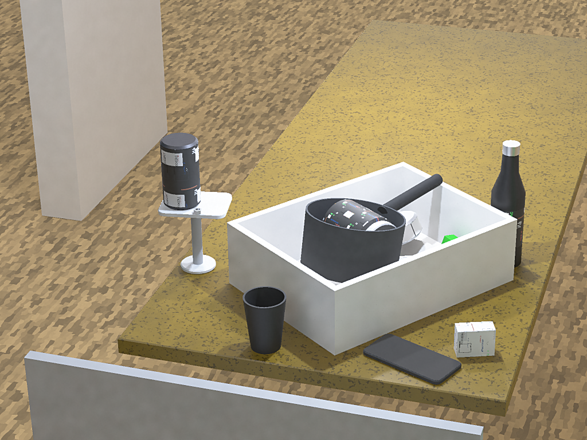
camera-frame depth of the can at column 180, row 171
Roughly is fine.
approx. 2.5 m
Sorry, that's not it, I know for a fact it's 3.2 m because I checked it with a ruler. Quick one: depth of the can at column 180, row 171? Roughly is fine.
3.2 m
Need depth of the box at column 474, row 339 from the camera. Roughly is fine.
approx. 3 m
